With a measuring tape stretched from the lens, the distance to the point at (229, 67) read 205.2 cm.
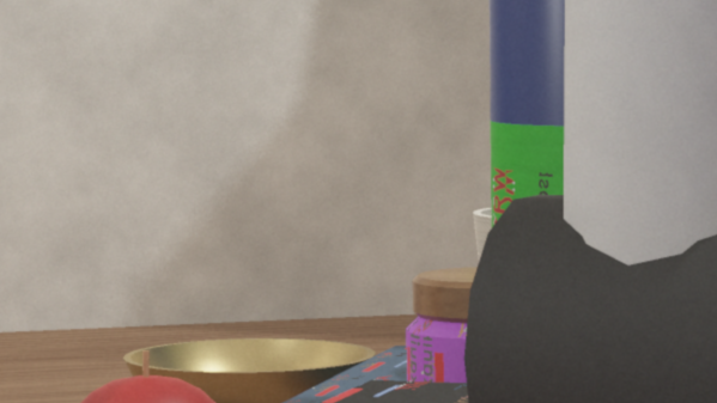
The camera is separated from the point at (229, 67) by 205.2 cm.
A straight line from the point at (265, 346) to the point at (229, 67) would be 40.4 cm long.
